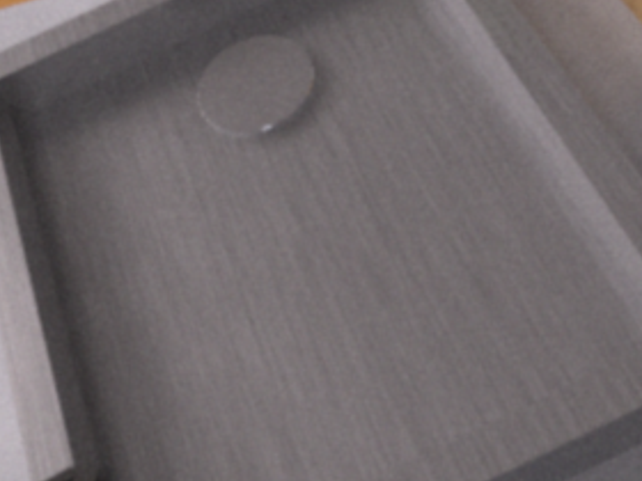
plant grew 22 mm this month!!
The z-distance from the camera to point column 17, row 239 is 191 mm.
